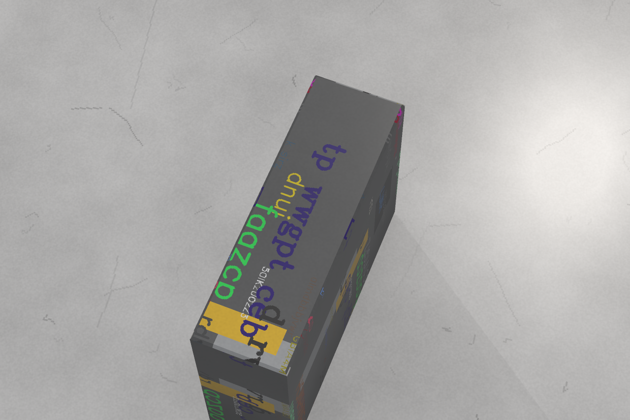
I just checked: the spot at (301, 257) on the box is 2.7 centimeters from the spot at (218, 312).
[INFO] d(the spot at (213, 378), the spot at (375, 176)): 7.2 centimeters
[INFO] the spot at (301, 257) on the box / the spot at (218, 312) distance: 2.7 centimeters
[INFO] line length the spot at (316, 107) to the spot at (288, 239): 4.2 centimeters
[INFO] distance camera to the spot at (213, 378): 38.2 centimeters
